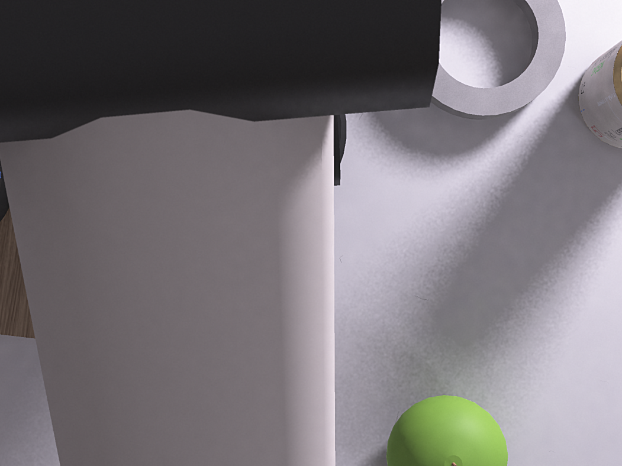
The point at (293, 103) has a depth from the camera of 247 millimeters.
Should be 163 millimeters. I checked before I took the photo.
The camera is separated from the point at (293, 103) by 163 millimeters.
